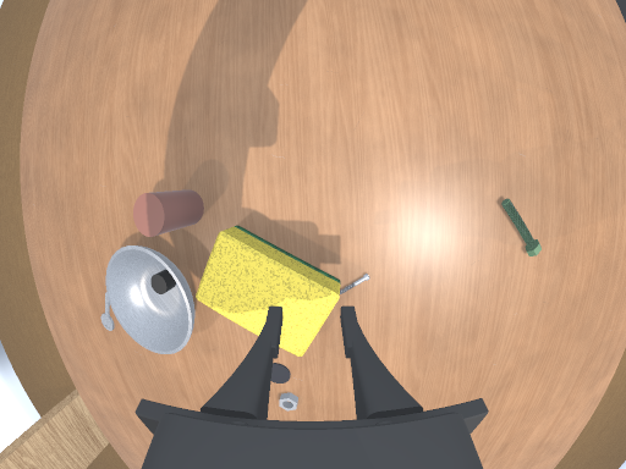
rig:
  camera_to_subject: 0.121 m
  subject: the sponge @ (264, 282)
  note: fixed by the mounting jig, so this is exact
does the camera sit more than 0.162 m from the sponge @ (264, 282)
Nope
